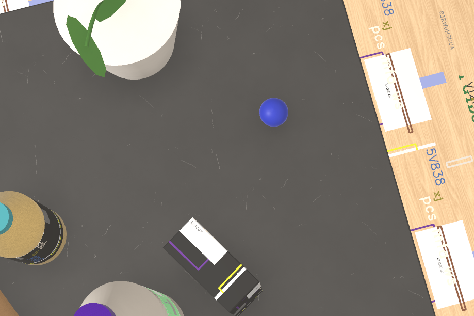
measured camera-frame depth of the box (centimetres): 79.6
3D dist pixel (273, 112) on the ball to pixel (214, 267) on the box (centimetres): 23.1
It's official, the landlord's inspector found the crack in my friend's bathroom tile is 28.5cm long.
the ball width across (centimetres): 3
